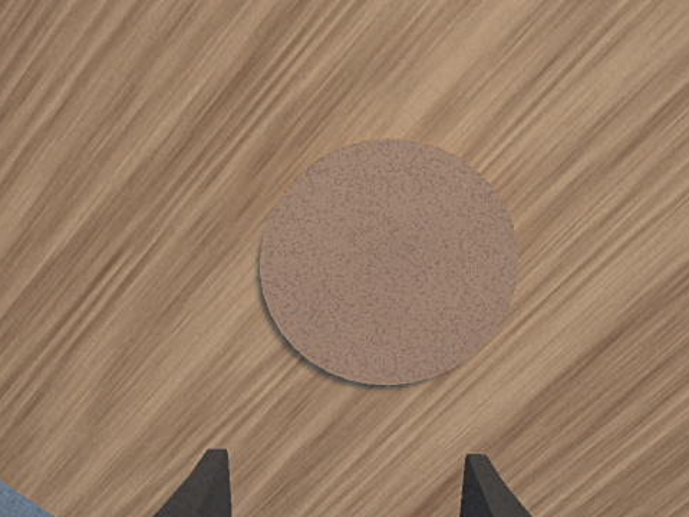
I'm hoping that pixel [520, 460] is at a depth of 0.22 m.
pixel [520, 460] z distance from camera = 0.243 m.
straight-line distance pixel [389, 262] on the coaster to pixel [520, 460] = 0.103 m.
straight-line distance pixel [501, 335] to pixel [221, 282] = 0.108 m.
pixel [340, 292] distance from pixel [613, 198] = 0.102 m.
